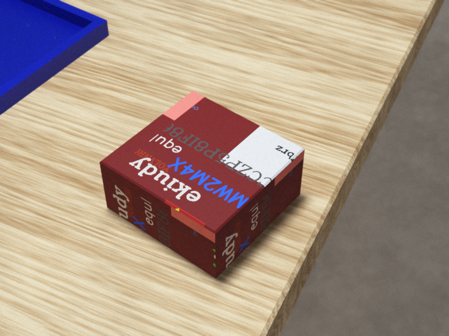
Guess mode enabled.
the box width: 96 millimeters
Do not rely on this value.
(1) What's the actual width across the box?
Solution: The box measures 77 millimeters across.
